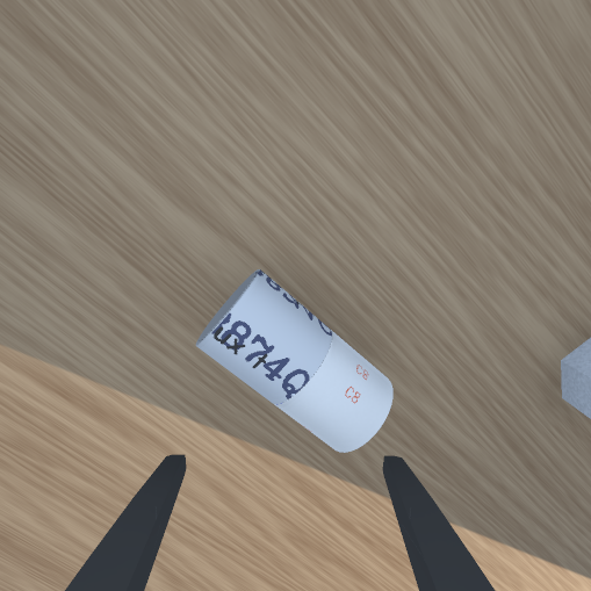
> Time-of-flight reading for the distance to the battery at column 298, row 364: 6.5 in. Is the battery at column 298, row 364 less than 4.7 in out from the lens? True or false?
false
